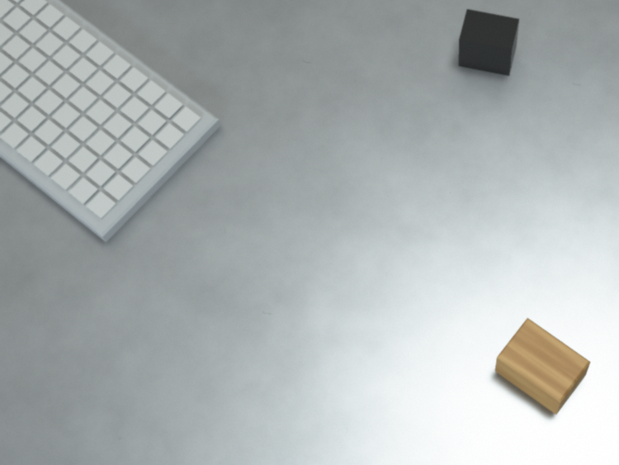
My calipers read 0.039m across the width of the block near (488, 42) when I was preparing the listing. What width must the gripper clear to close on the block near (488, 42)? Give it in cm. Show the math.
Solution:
Actual span ≈ 3.9 cm, as given
There's nothing to calculate: the width is 3.9 cm.
